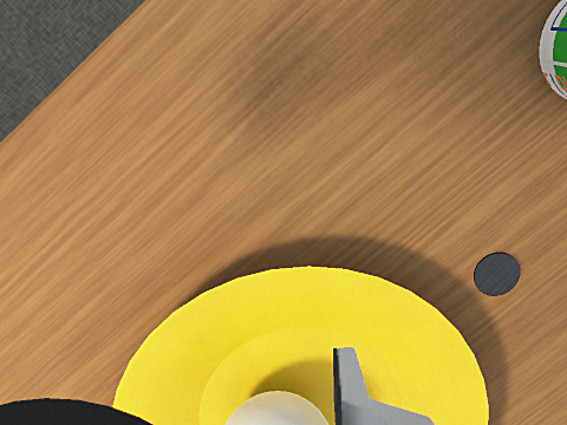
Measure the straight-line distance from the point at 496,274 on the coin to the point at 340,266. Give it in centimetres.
Roughly 8 centimetres
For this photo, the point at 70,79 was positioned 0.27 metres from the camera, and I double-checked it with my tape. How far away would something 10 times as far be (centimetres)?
270 centimetres
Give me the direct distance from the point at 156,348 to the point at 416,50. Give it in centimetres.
Roughly 18.4 centimetres
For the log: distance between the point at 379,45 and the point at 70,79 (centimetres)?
Roughly 13.7 centimetres
